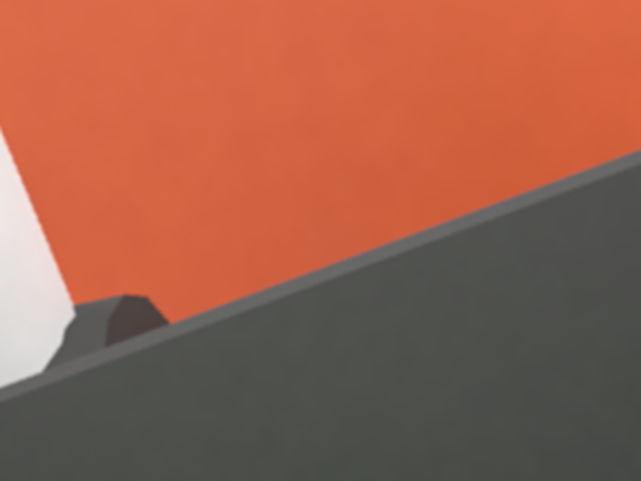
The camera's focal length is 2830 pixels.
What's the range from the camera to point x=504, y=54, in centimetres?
123.5 cm
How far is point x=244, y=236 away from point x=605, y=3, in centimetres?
22.7 cm
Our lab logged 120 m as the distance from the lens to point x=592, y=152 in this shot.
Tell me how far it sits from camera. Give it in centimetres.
Roughly 123.6 cm. The 120 m figure must have the wrong number or unit.
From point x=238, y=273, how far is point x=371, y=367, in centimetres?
45.5 cm
